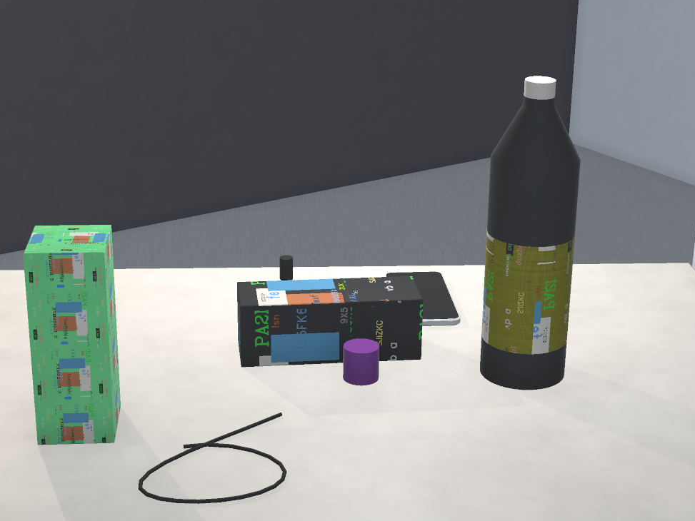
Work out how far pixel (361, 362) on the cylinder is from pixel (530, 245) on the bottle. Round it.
0.2m
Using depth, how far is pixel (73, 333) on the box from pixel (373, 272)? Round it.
0.5m
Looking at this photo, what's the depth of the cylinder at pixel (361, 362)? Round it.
1.4m
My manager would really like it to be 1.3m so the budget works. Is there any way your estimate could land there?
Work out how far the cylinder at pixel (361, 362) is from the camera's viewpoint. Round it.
1.4m
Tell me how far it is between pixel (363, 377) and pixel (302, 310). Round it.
0.1m
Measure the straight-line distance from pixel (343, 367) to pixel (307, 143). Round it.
3m
